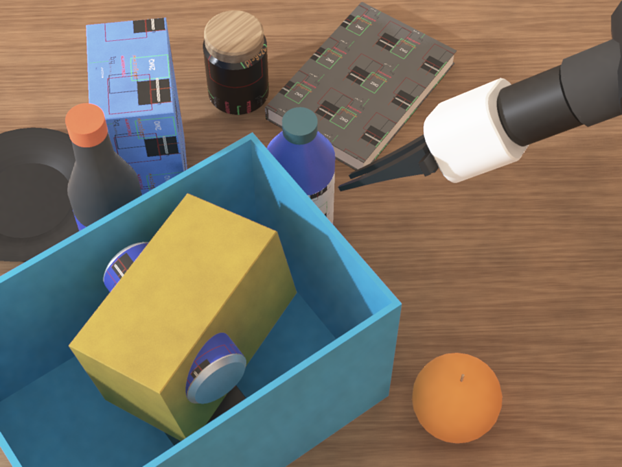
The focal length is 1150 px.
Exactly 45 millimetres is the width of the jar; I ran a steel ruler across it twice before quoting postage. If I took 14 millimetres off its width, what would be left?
31 millimetres
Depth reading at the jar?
816 millimetres
